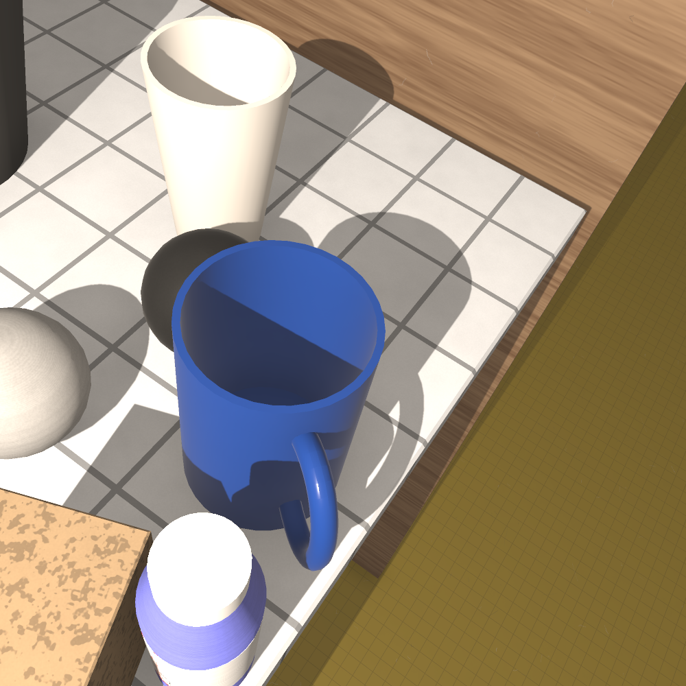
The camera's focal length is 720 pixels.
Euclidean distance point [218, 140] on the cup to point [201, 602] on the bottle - 22 centimetres
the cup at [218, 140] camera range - 34 centimetres
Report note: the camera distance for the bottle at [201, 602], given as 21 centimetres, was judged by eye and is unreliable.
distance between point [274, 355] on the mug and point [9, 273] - 16 centimetres
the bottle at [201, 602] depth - 20 centimetres
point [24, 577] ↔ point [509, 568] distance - 120 centimetres
